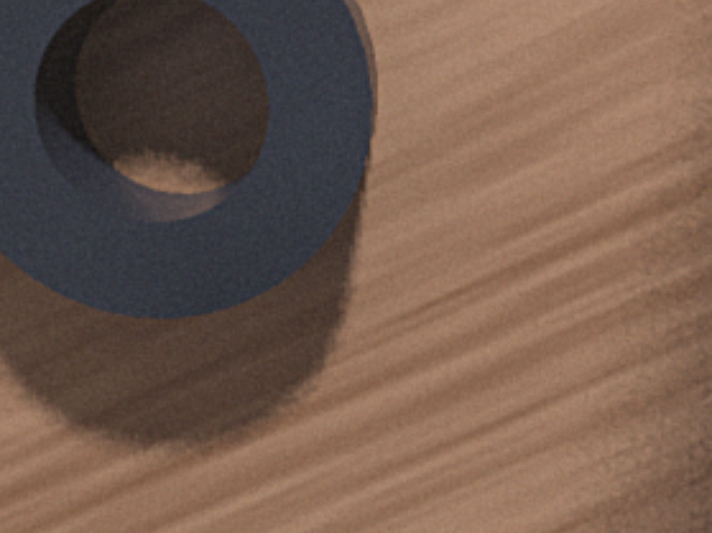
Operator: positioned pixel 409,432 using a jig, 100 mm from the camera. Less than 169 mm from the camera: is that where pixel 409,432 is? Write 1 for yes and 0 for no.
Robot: 1
